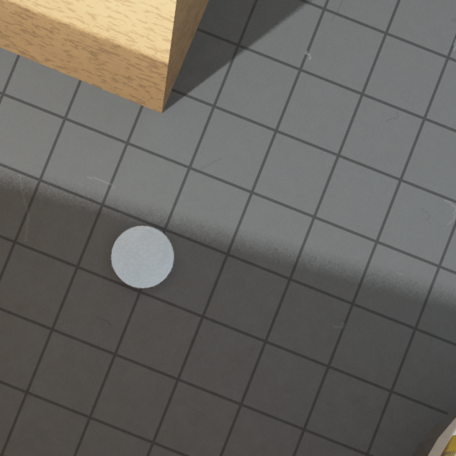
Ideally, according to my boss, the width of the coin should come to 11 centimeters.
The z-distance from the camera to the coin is 71.1 centimeters.
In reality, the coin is 1.9 centimeters wide.
